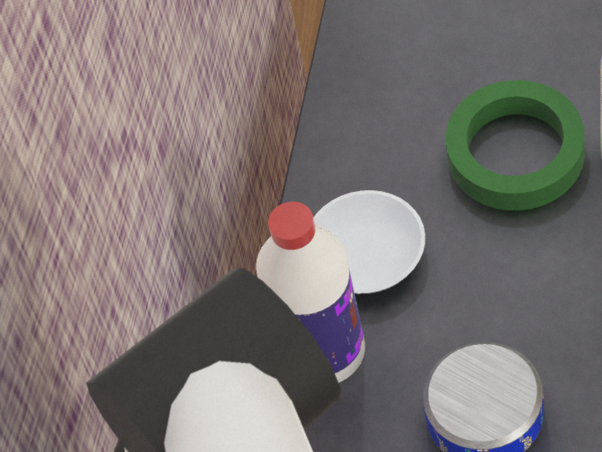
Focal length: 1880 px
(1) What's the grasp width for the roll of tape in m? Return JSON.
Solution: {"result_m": 0.11}
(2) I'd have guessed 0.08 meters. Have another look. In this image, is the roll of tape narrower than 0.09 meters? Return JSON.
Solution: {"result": false}
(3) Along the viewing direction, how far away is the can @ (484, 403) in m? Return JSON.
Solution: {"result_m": 1.32}
